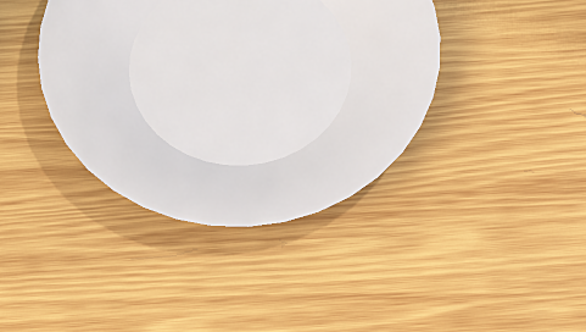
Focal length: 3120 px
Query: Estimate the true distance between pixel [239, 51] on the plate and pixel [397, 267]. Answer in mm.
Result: About 105 mm, straight-line.
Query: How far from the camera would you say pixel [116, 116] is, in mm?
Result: Close to 1145 mm.
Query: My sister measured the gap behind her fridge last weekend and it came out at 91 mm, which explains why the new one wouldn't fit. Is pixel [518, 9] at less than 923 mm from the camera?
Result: no
